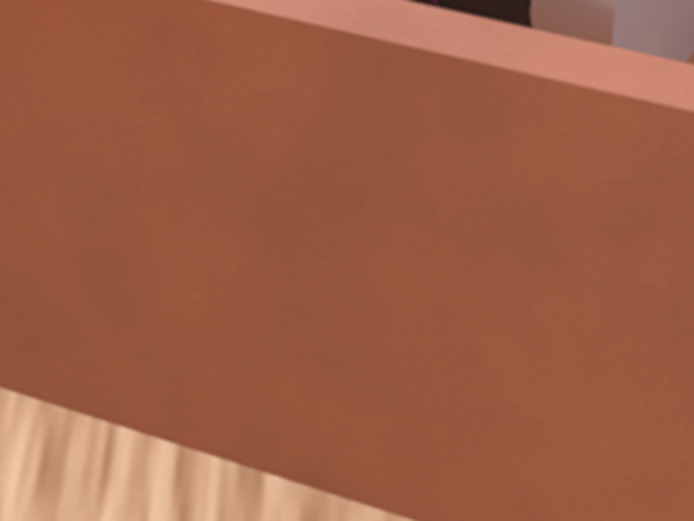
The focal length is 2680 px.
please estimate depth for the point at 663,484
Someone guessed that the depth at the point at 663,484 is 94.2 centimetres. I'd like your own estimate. 36.3 centimetres
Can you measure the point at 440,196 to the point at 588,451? 4.1 centimetres
